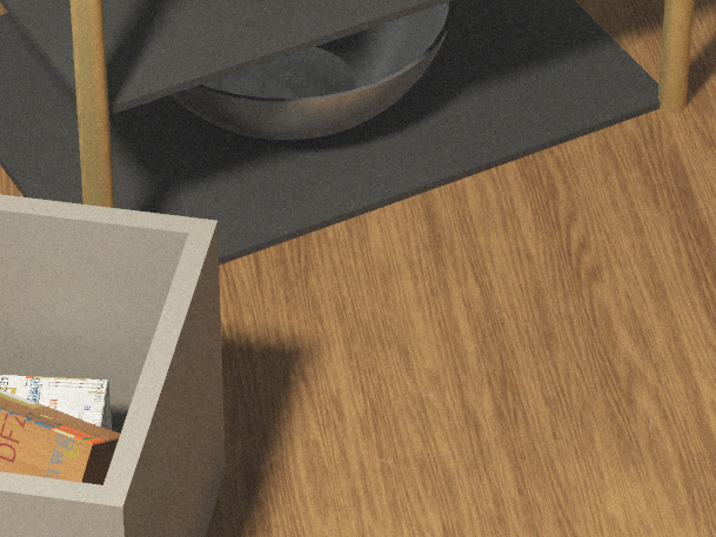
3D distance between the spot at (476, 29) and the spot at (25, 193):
30 cm.
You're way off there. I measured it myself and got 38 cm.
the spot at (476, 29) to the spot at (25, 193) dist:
38 cm.
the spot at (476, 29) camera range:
261 cm.
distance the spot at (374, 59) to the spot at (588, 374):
36 cm.
